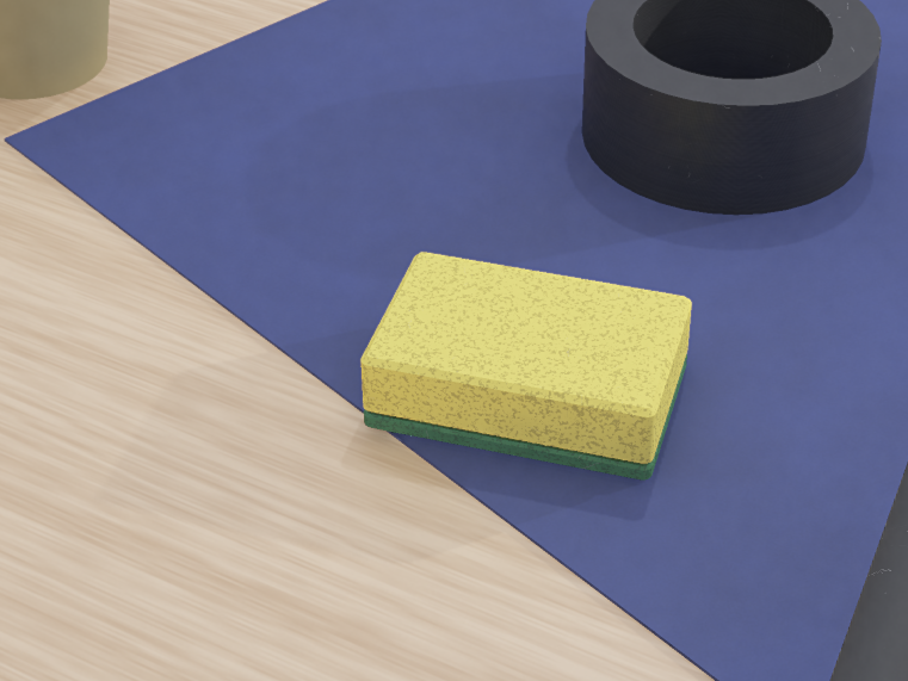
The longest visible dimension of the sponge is 9.8 cm.
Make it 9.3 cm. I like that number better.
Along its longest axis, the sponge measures 9.8 cm.
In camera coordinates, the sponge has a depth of 59.9 cm.
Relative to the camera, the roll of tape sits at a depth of 68.9 cm.
